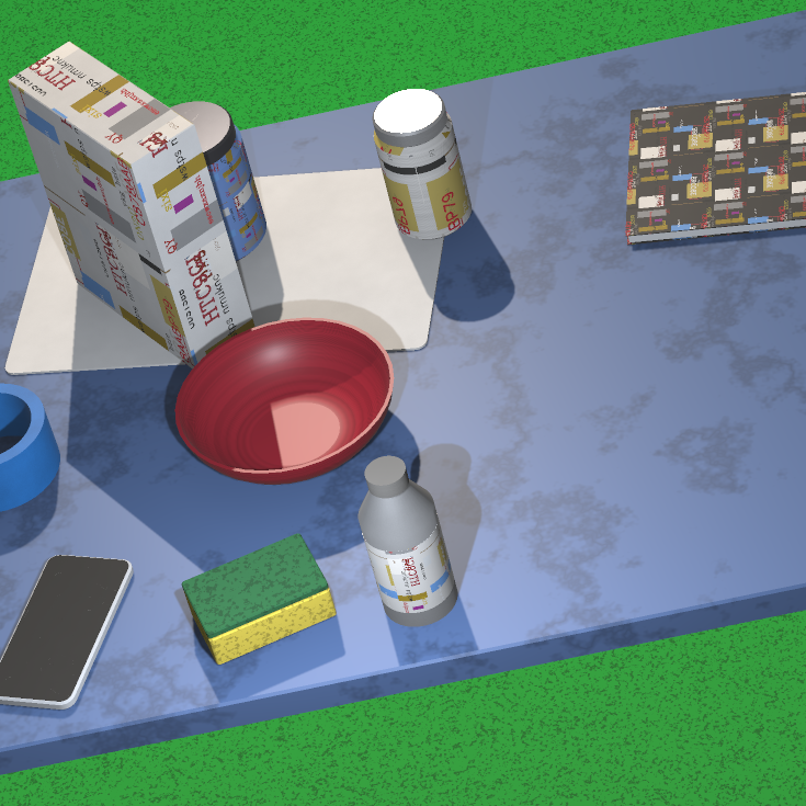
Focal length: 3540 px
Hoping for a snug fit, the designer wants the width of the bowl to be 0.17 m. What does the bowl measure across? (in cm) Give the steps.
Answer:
Distance ≈ 275.7 cm
Endpoints: (177, 401), (389, 401)
Apparent span = 389 − 177 = 212 px
Actual span = distance × apparent span ÷ focal length = 275.7 × 212 ÷ 3540 = 16.5 cm
